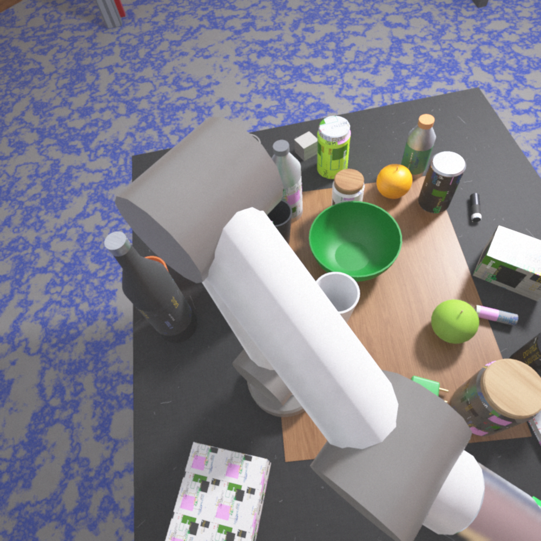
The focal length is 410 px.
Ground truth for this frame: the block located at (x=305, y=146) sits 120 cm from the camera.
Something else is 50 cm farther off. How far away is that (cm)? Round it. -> 170 cm.
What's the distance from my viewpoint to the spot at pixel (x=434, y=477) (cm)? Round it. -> 40 cm.
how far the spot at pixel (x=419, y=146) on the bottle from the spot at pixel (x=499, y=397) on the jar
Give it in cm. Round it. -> 65 cm.
